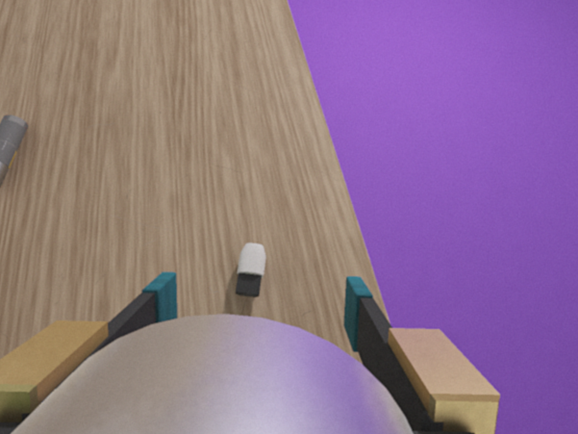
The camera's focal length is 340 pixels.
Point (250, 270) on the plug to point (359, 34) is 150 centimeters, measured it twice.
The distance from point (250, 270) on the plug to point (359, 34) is 150 centimeters.
